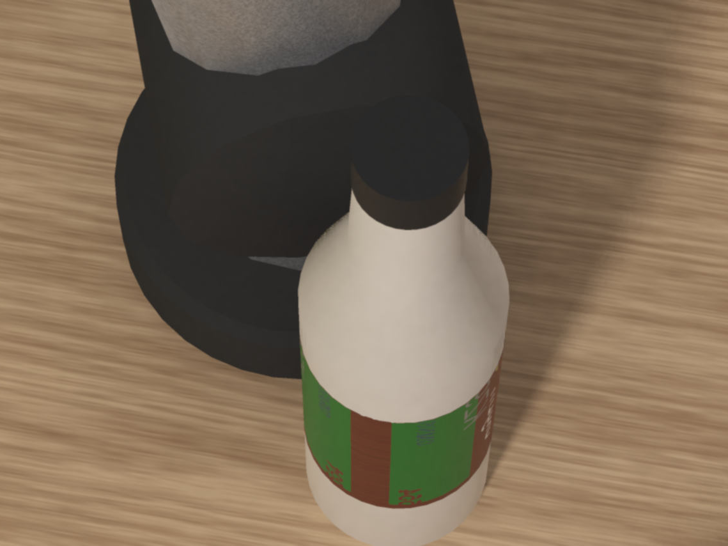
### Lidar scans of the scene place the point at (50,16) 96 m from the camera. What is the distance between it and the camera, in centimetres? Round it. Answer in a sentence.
I think there's been a mix-up: it looks like 96 centimeters, not 96 m.

